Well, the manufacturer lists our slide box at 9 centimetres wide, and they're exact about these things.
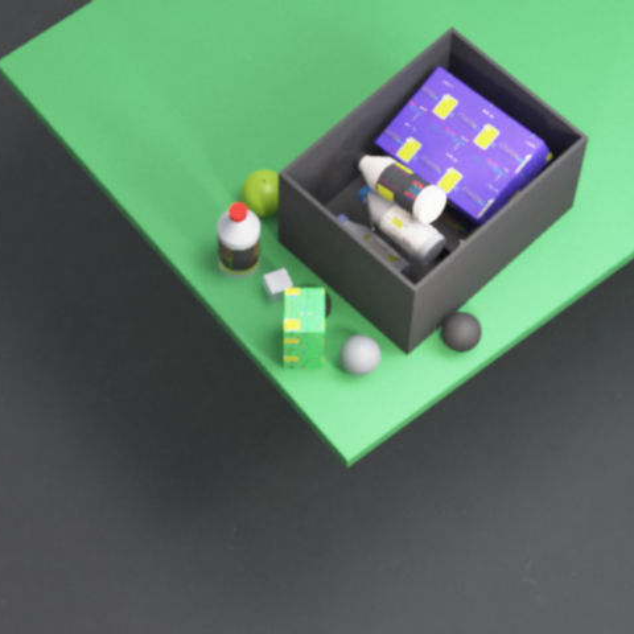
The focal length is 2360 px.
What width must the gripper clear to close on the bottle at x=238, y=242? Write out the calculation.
Distance from the camera ≈ 380.5 cm
Endpoints: (218, 240), (259, 240)
Size in the image = 259 - 218 = 41 px
Actual size = distance from the camera · size in the image / focal length = 380.5 · 41 / 2360 = 6.6 cm
